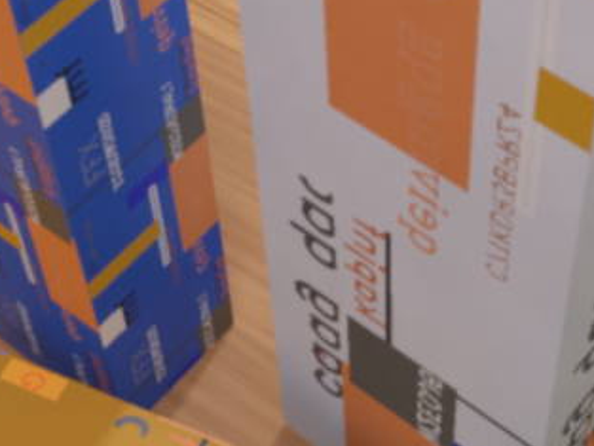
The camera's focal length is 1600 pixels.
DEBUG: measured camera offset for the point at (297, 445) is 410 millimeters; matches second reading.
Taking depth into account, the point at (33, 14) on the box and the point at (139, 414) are 125 millimeters apart.
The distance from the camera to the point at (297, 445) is 410 millimeters.
